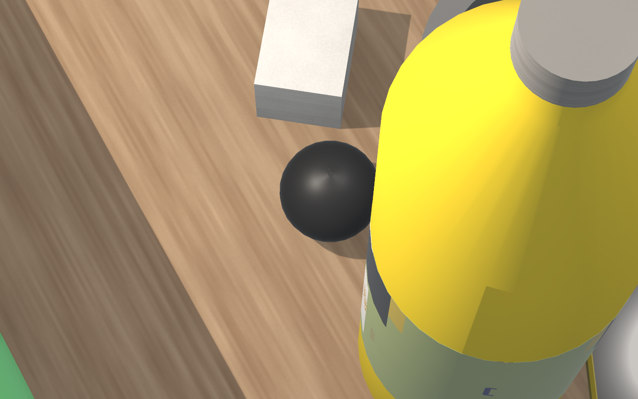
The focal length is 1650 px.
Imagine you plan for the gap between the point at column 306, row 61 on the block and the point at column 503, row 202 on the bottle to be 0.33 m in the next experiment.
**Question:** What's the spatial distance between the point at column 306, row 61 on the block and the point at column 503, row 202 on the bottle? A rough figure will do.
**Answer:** 0.27 m.

